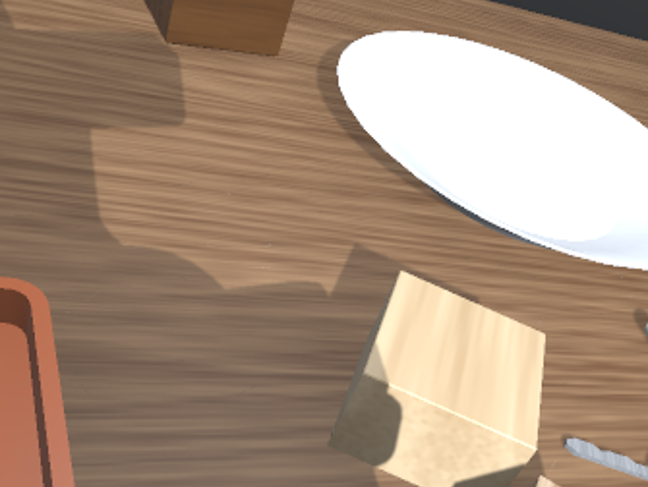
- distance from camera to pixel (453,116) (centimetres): 41.6
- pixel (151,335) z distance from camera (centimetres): 23.5
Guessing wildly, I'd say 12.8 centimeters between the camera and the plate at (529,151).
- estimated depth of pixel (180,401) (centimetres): 21.9
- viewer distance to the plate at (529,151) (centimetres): 41.3
